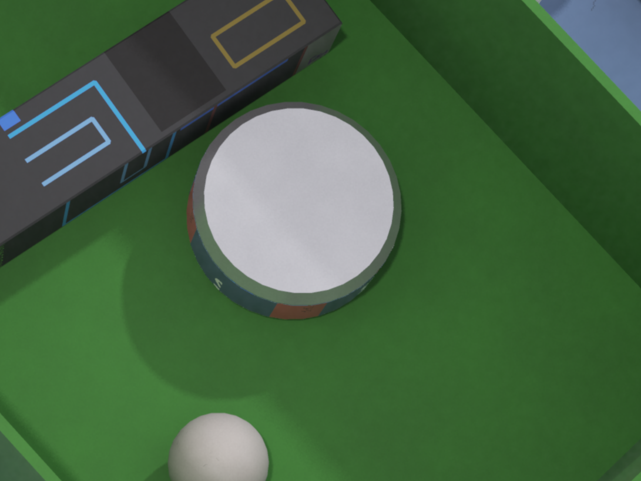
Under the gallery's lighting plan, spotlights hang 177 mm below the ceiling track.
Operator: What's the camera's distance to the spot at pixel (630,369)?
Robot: 1006 mm.
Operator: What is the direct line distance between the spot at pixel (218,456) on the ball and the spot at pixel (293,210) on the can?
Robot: 105 mm.
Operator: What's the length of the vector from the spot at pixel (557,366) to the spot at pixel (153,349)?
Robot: 169 mm.
